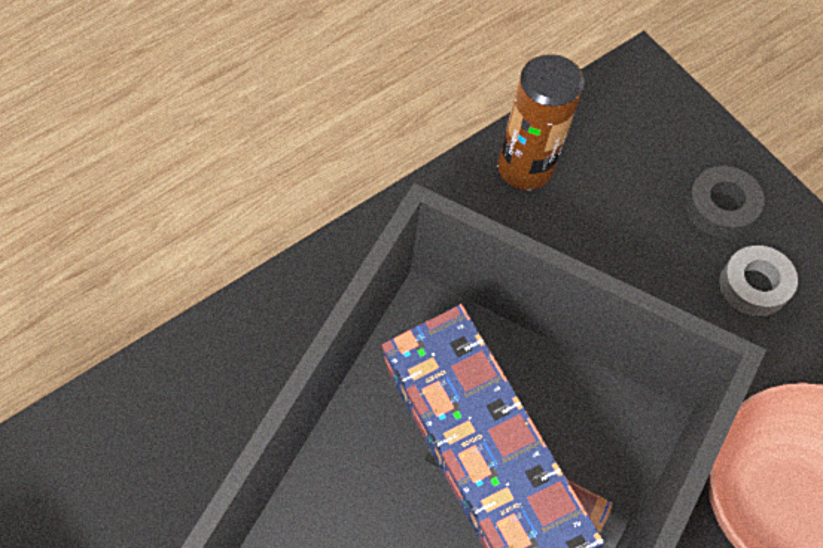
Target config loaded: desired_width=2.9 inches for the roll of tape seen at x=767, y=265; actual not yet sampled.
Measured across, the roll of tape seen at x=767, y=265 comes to 2.6 inches.
